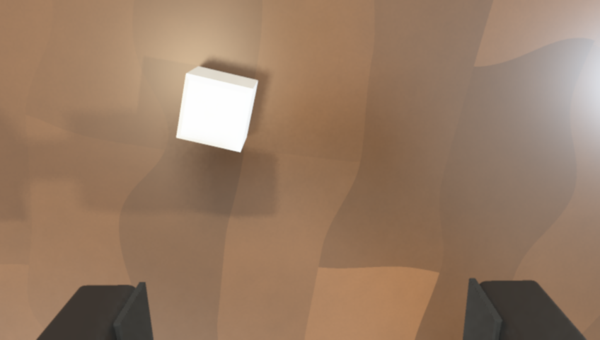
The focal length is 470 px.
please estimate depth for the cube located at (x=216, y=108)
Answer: 5.3 inches
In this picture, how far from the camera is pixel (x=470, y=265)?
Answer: 6.9 inches
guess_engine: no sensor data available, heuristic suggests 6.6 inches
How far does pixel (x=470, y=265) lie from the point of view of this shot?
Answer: 6.9 inches
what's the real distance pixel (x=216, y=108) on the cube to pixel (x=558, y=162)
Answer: 4.6 inches
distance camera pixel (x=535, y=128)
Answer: 6.2 inches
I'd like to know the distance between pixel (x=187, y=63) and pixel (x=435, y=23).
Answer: 3.1 inches
